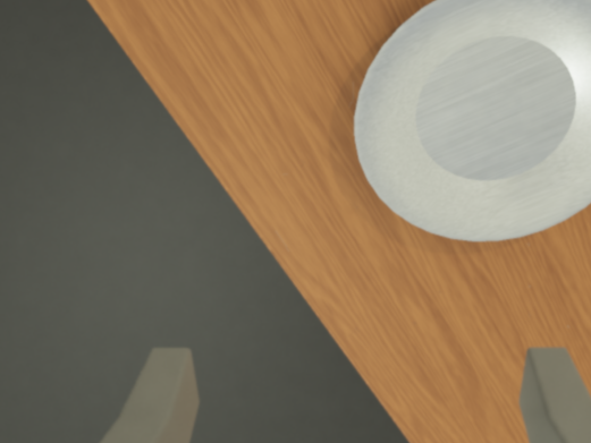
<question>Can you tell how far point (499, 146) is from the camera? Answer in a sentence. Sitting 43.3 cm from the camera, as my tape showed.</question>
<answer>The distance between the lens and point (499, 146) is 43.3 cm.</answer>
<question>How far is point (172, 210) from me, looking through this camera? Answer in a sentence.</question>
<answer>Point (172, 210) is at a depth of 127.3 cm.</answer>
